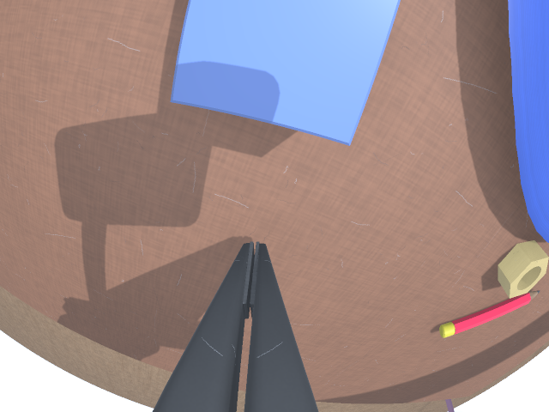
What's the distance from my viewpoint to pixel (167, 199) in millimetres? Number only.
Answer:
111
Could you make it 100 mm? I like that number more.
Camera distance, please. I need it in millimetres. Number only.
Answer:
111
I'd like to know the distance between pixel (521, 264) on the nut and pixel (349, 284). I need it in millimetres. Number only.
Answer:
107
